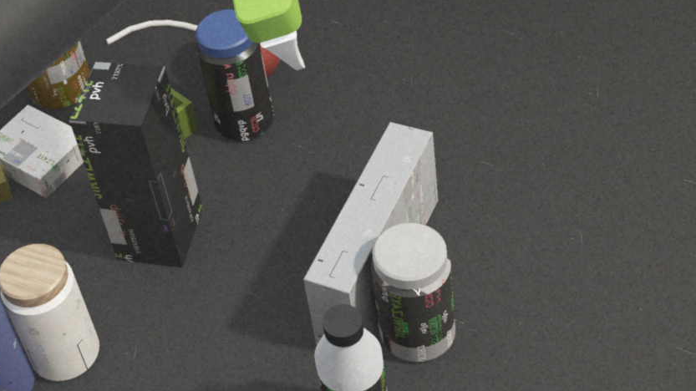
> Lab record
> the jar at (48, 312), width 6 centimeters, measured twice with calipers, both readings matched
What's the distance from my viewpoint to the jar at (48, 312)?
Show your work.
Physical span = 6.0 cm (your figure)
Edges: (14, 325), (82, 298)
Apparent span = sqrt((82 - 14)**2 + (325 - 298)**2) = 73 px
Focal length ~ 1330 px
Depth = focal length * physical span / apparent span = 1330 * 6.0 / 73 = 109.3 cm
